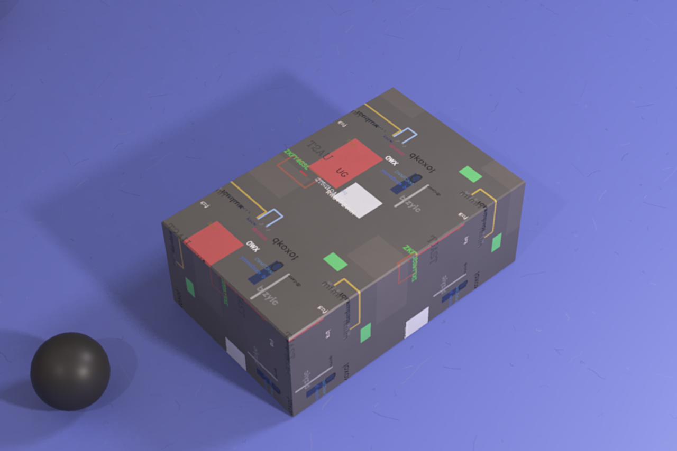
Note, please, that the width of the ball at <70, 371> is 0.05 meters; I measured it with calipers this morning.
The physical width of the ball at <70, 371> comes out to 0.05 meters.
